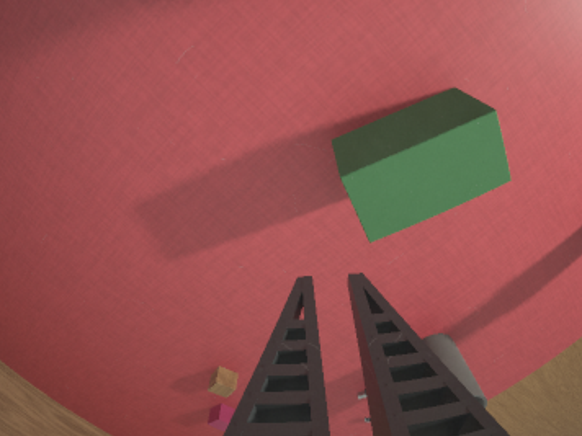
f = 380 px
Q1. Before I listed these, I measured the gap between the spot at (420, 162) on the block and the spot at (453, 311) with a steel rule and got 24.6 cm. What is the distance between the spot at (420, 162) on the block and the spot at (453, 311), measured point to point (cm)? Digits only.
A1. 24.6

